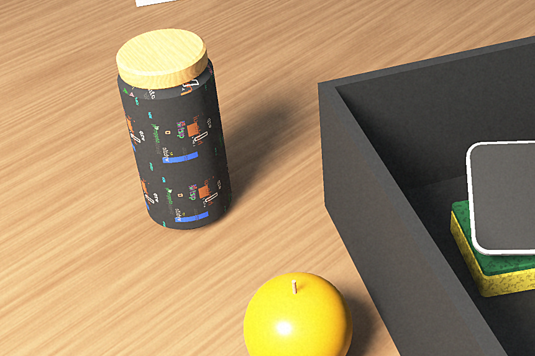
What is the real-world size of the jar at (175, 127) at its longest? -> 15.8 centimetres.
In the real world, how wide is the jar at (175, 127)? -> 6.7 centimetres.
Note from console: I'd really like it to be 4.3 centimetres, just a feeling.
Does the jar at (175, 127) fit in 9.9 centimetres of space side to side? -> Yes.
